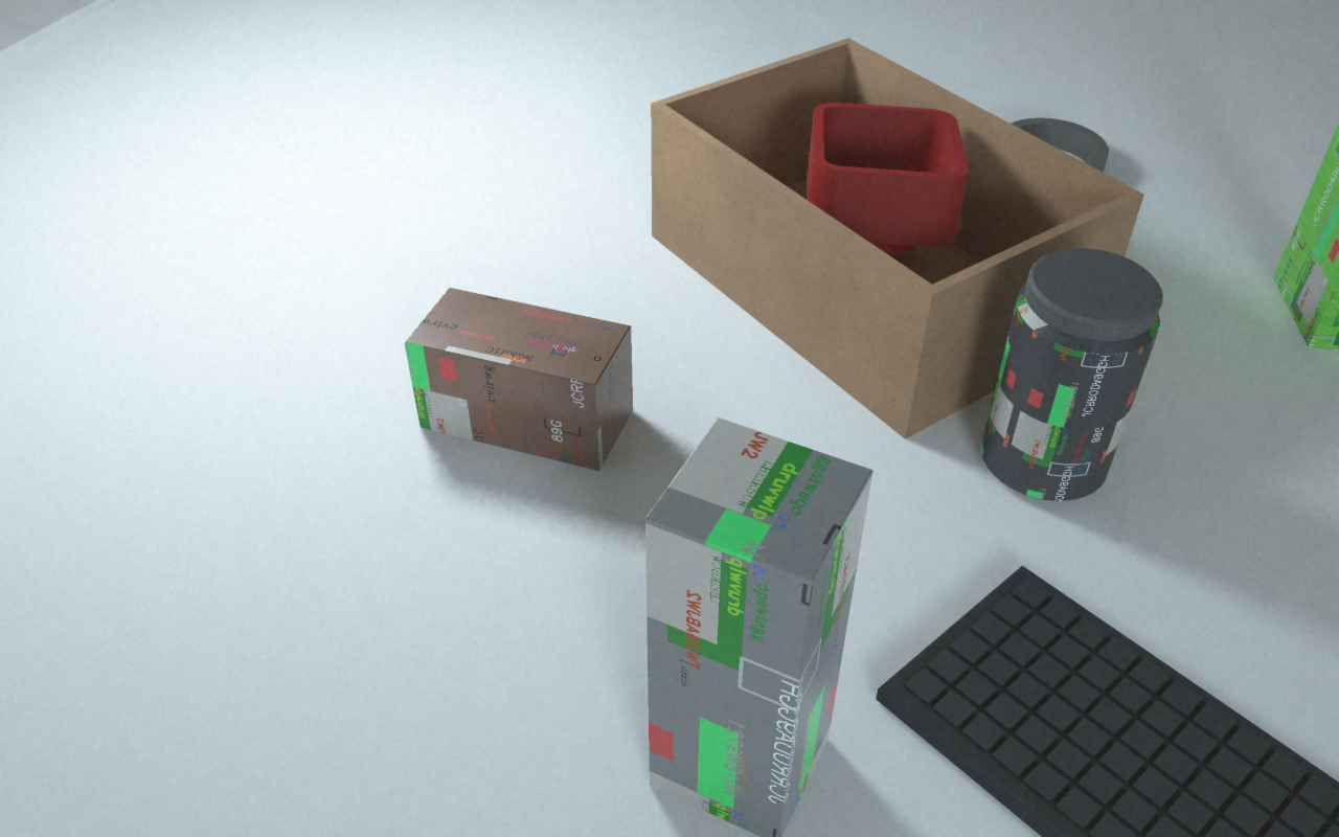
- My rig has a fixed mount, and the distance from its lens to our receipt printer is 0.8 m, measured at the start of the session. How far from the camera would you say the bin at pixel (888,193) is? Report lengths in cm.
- Around 80.6 cm.
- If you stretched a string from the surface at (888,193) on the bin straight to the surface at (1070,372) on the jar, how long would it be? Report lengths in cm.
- Straight line: 19.8 cm.
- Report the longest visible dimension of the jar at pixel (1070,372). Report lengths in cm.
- I make the jar at pixel (1070,372) about 15.8 cm.
